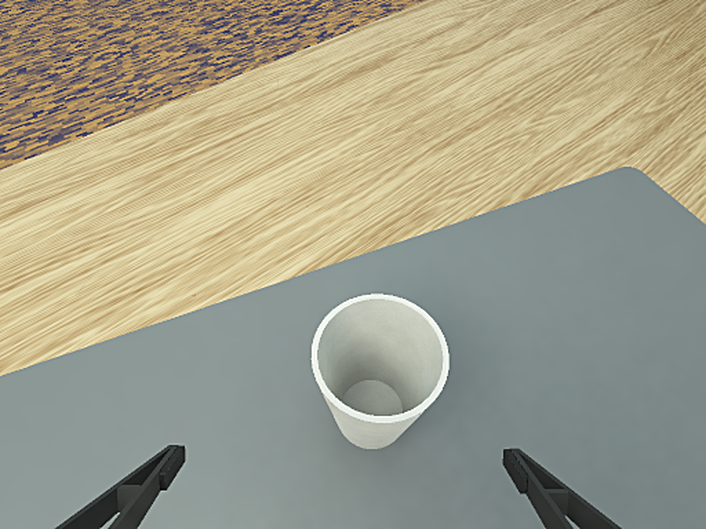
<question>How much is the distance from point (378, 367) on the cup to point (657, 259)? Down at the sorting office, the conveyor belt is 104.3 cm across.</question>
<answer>roughly 27.8 cm</answer>
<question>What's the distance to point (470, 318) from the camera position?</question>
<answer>Around 34.4 cm.</answer>
